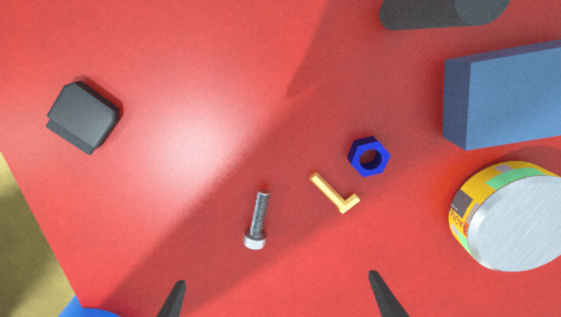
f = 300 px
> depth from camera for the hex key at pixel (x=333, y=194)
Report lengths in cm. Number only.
24
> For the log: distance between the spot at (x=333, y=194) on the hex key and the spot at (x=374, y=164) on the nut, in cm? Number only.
4
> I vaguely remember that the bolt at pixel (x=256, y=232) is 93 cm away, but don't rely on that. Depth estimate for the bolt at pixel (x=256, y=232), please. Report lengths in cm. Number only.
24
